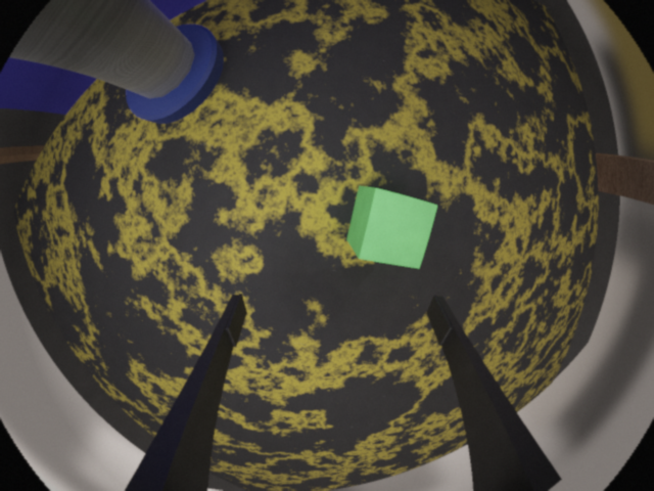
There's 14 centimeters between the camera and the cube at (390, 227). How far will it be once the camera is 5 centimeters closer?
9 centimeters
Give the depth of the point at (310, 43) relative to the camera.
14 centimeters
